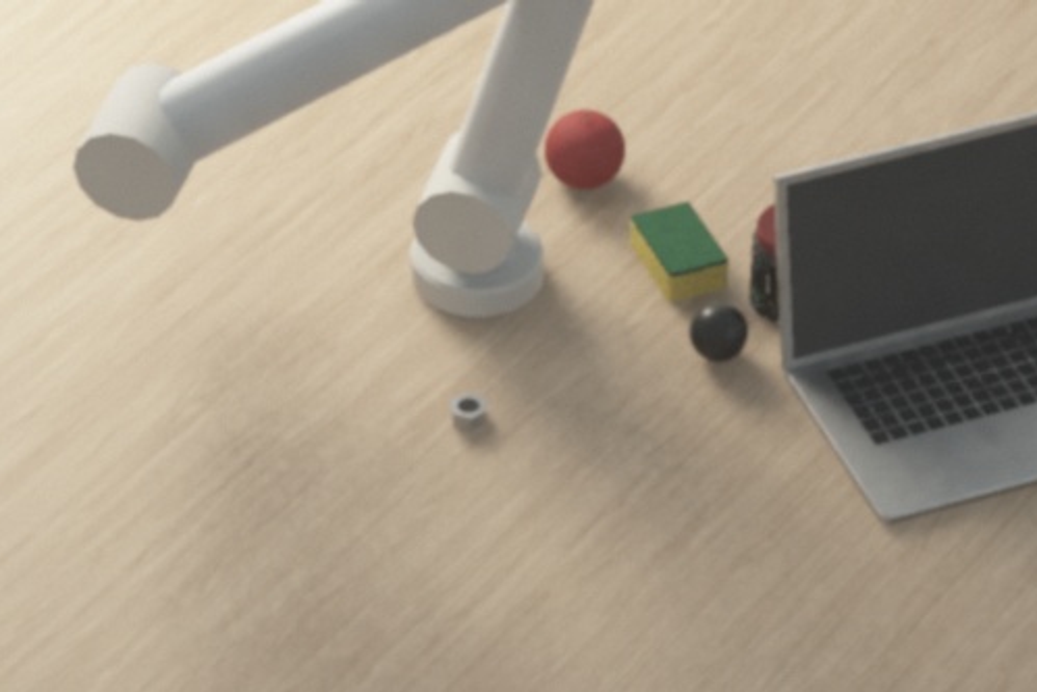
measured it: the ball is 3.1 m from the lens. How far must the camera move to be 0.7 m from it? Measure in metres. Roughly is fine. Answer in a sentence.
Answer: That comes to 2.4 m.
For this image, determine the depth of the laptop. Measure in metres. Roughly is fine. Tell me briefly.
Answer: 3.1 m.
